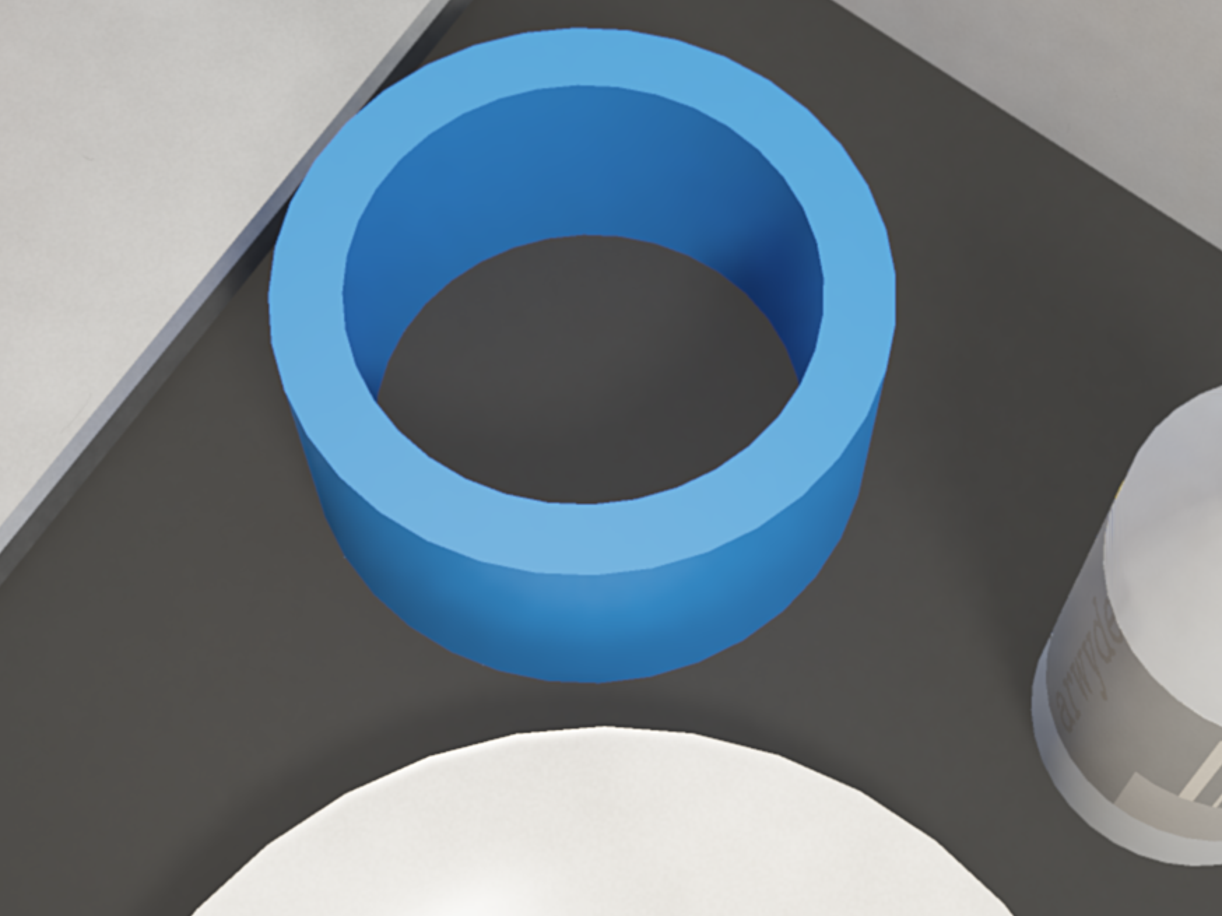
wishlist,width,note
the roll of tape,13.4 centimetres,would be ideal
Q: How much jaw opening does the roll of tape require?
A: Somewhere near 9.7 centimetres.
